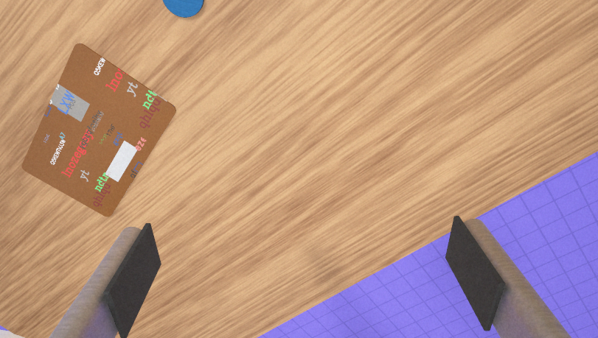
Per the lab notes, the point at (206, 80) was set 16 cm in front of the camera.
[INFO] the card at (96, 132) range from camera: 17.3 cm
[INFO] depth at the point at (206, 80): 16 cm
